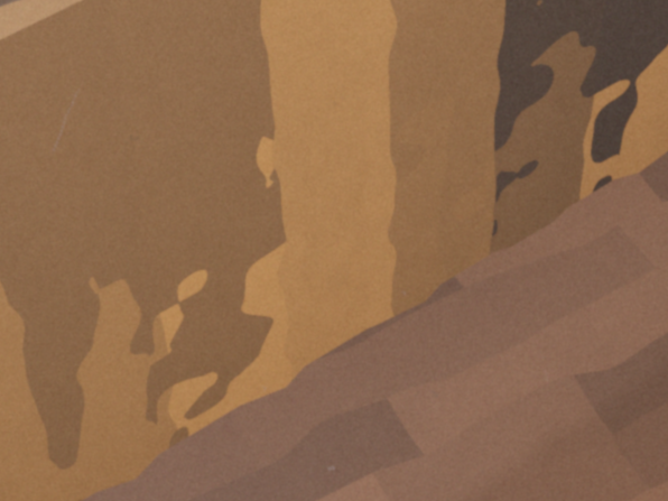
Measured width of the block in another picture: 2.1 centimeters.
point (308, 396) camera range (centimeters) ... 60.8
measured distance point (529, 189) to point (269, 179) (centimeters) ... 11.6
